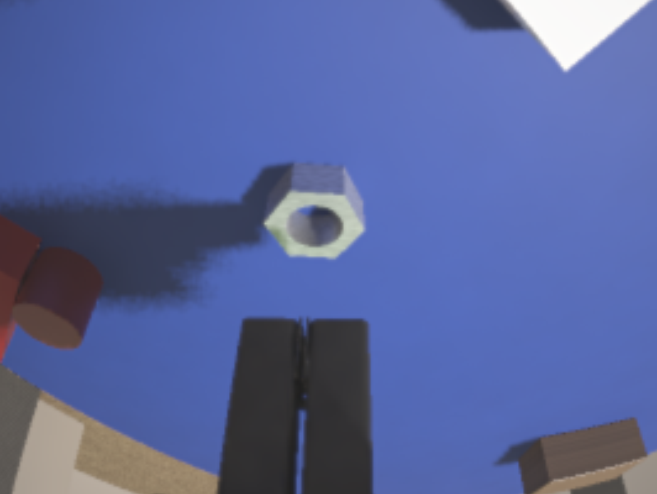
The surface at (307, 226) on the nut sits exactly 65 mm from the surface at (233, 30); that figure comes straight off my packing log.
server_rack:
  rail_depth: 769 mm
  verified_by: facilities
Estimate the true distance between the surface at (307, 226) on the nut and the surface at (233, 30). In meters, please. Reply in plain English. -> From the surface at (307, 226) on the nut to the surface at (233, 30) it is 0.065 metres.
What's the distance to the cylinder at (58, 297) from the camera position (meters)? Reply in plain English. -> The depth at the cylinder at (58, 297) is 0.147 metres.
